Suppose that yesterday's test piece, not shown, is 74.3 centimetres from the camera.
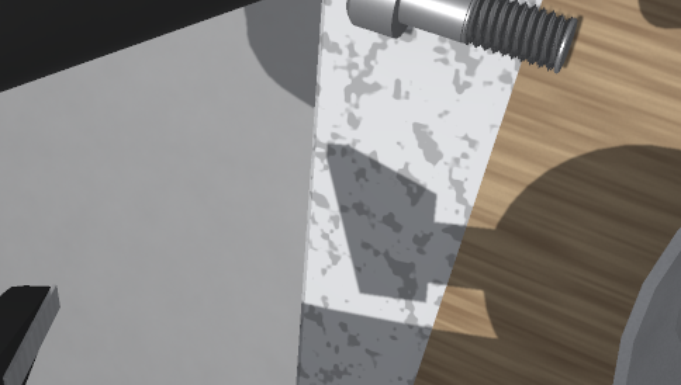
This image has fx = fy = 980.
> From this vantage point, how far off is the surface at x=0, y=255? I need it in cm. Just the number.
151.6
